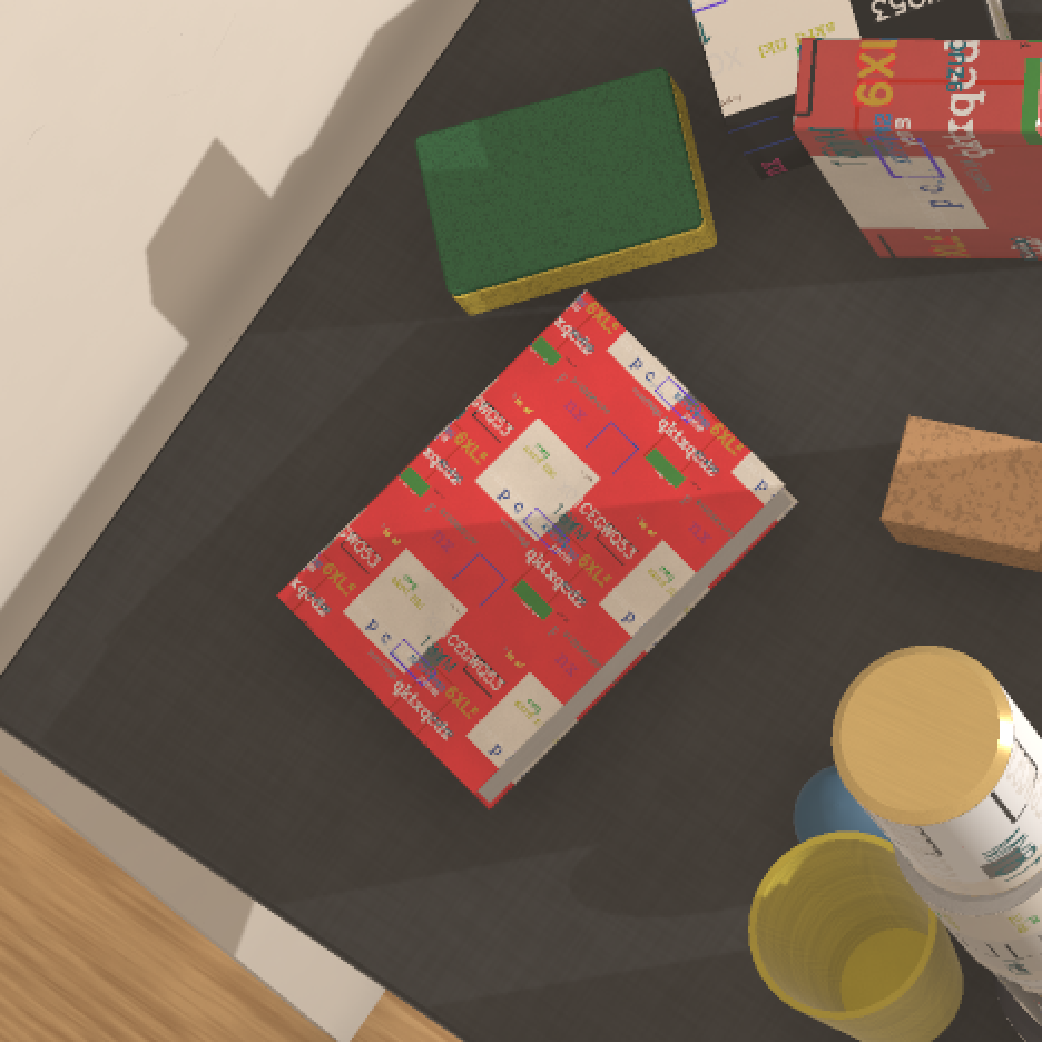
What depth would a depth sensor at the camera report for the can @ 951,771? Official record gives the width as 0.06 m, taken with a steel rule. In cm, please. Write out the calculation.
Actual size ≈ 6.0 cm, as given
Endpoints: (880, 827), (1021, 714)
Apparent size = √((1021 − 880)² + (827 − 714)²) = 181 px
Focal length ≈ 8890 px
Depth = focal length × actual size ÷ apparent size = 8890 × 6.0 ÷ 181 = 294.7 cm
